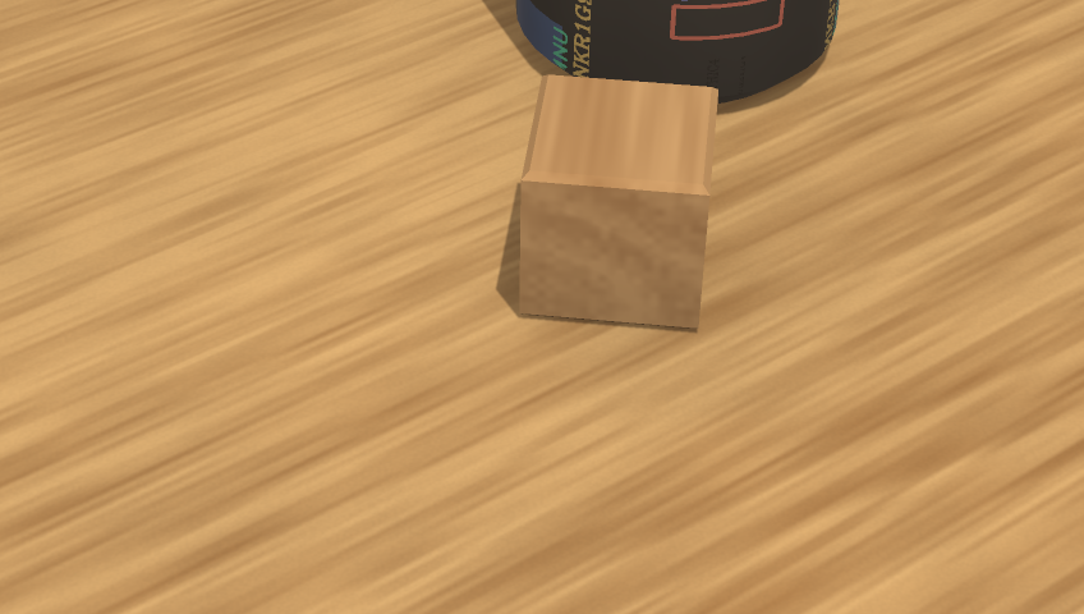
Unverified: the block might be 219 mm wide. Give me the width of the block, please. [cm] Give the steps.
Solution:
Depth ~ 36.2 cm
Edges: (521, 192), (708, 208)
Size in pixels = sqrt((708 - 521)**2 + (208 - 192)**2) = 188 px
Focal length ~ 2050 px
Actual size = depth * size in pixels / focal length = 36.2 * 188 / 2050 = 3.3 cm
